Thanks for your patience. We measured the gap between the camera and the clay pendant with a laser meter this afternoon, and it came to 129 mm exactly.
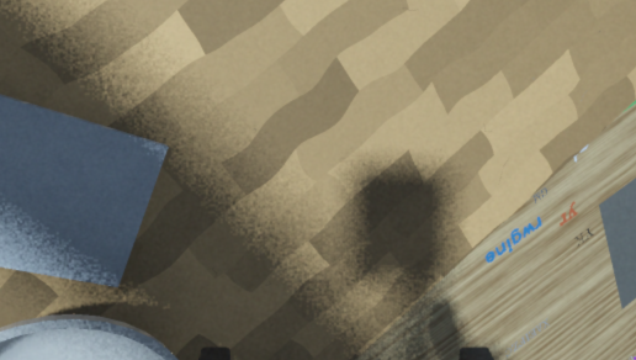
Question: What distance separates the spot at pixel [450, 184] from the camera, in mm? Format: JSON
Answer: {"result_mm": 220}

